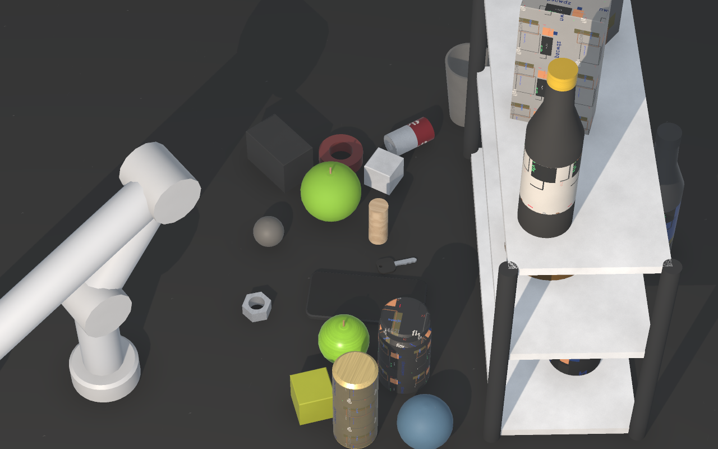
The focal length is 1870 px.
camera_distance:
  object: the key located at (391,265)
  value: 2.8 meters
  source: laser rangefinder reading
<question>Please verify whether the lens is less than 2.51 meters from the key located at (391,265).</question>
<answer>No</answer>
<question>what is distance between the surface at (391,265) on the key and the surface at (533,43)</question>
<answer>0.55 meters</answer>
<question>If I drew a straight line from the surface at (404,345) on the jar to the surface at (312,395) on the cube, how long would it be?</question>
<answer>0.15 meters</answer>
